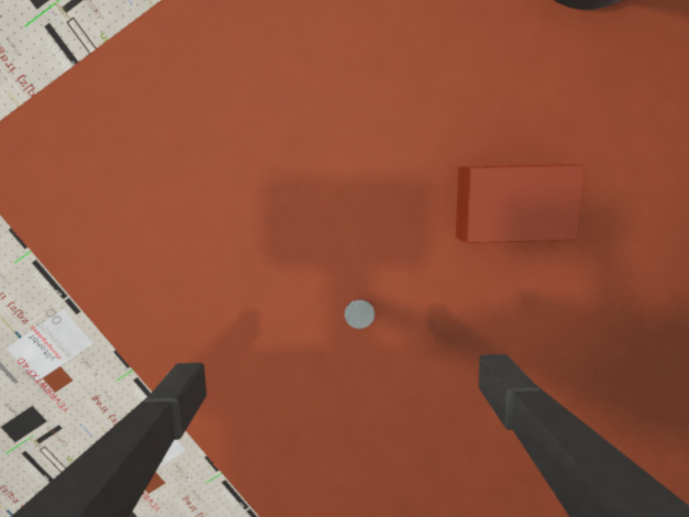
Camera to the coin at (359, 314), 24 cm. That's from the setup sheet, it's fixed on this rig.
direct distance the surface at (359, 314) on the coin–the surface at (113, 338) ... 13.8 cm
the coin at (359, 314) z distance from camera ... 24 cm
